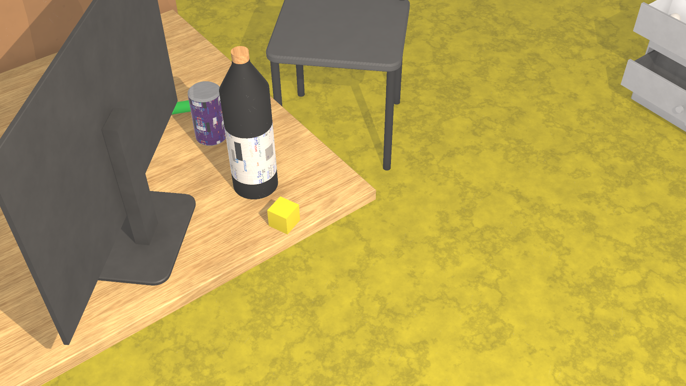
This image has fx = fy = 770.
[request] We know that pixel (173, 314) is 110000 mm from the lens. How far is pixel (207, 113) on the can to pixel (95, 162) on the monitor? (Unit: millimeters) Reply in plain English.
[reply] Close to 375 mm.
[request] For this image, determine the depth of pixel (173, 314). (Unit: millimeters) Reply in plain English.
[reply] 110000 mm can't be right. It looks like about 2320 mm.
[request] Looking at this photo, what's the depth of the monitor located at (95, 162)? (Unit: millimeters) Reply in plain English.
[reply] It's 1195 mm away.
